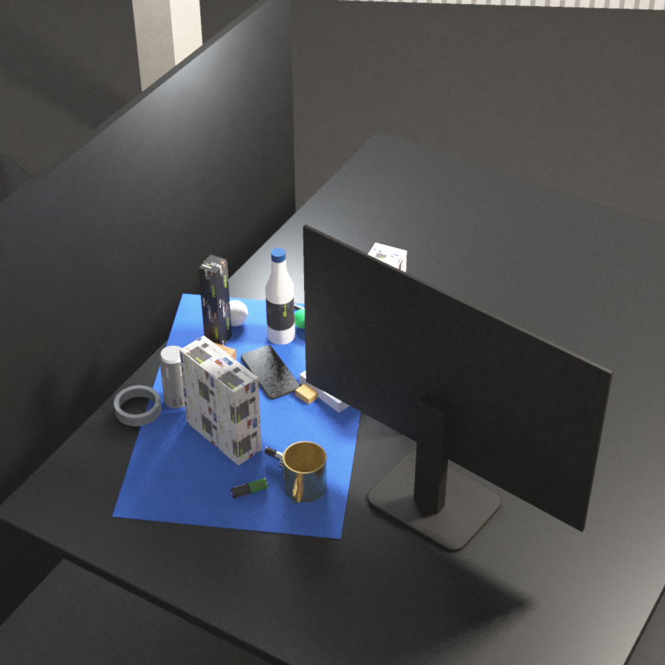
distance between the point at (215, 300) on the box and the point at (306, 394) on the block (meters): 0.27
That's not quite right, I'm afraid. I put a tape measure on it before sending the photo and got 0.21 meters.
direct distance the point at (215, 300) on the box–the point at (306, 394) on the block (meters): 0.21
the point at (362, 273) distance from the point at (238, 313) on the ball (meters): 0.49
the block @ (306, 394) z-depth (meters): 2.23
